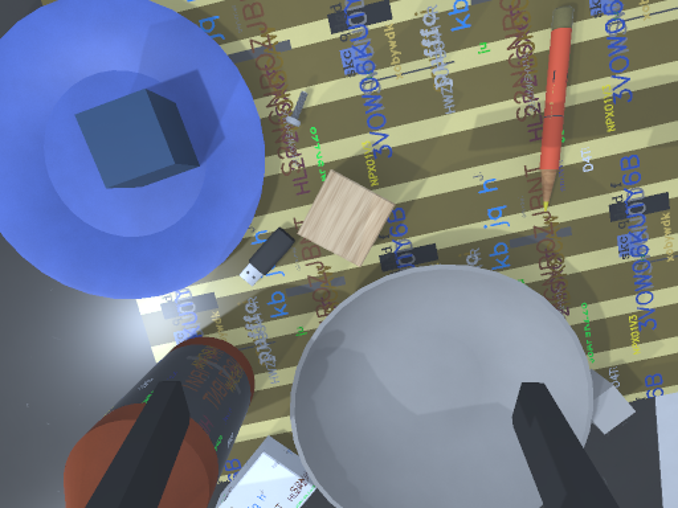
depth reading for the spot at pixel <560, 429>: 9 cm
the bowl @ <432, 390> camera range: 30 cm
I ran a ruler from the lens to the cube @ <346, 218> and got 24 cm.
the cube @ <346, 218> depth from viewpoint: 24 cm
